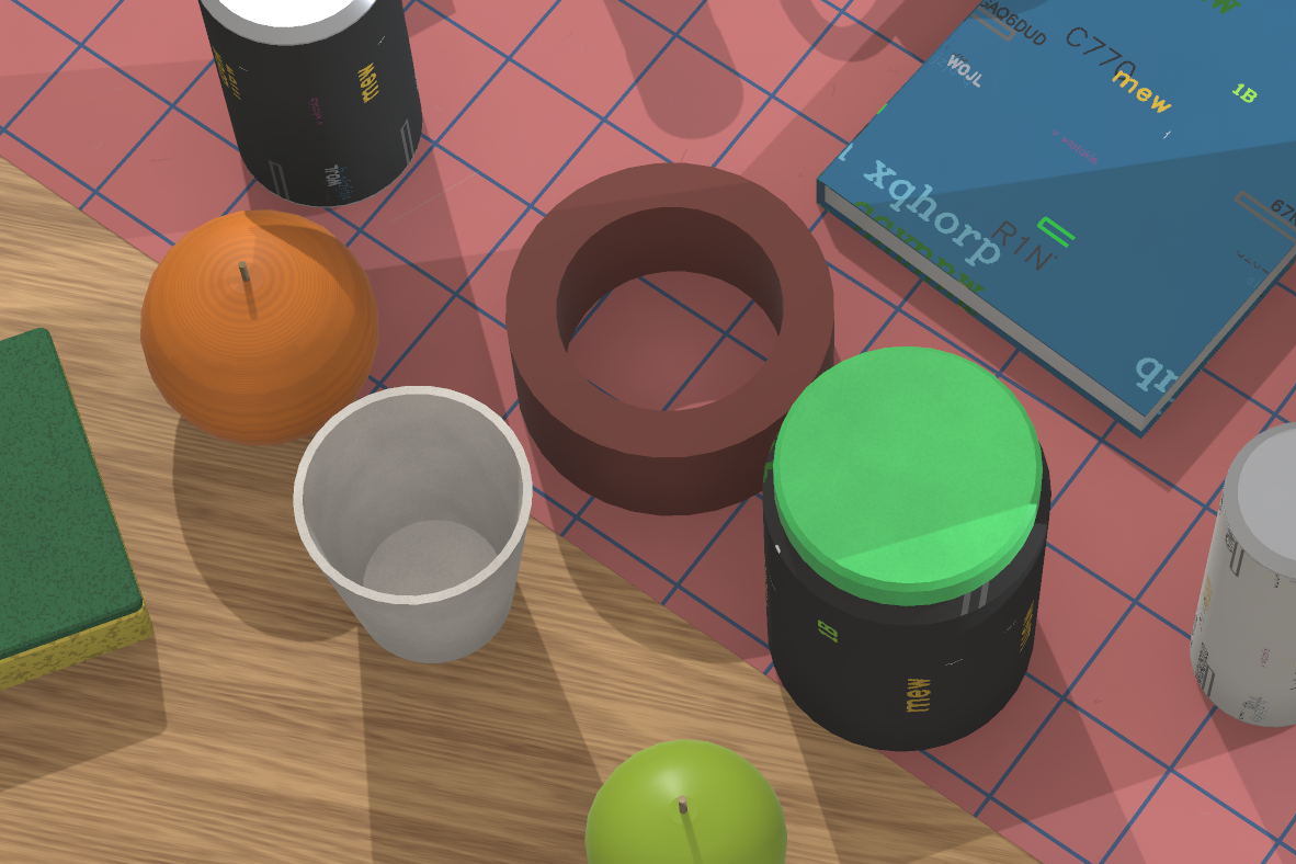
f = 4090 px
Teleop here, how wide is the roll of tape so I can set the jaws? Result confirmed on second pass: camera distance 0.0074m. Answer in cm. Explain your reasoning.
0.0074m can't be right, so I'll go by the picture.
Depth: about 136.2 cm
Edges: (509, 339), (833, 339)
Apparent span = 833 - 509 = 324 px
Physical span = depth * apparent span / focal length = 136.2 * 324 / 4090 = 10.8 cm
